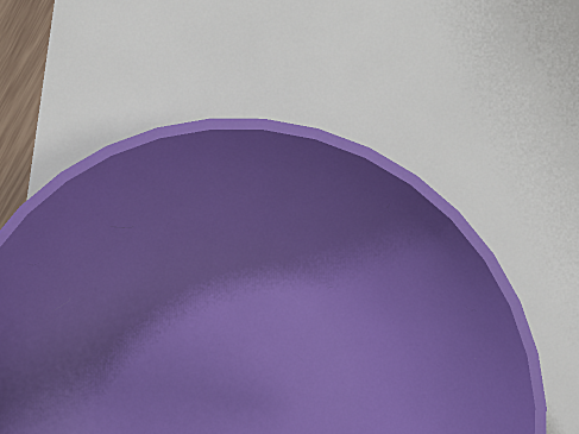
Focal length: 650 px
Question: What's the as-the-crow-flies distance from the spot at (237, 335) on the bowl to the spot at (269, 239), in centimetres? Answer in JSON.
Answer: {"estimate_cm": 3.3}

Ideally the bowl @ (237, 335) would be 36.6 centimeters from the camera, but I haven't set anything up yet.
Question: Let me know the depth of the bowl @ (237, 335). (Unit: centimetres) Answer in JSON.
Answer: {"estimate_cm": 20.9}

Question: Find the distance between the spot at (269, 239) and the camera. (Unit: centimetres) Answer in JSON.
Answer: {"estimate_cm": 20.6}

